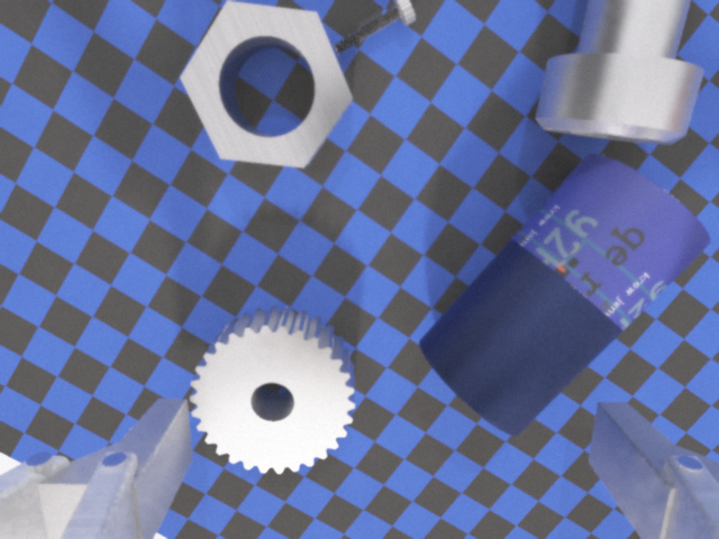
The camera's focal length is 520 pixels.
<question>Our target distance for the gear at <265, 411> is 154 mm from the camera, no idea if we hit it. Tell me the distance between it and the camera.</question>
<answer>Approximately 138 mm.</answer>
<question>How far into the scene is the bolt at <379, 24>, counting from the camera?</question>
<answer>Approximately 119 mm.</answer>
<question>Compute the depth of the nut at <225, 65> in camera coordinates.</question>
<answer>Approximately 112 mm.</answer>
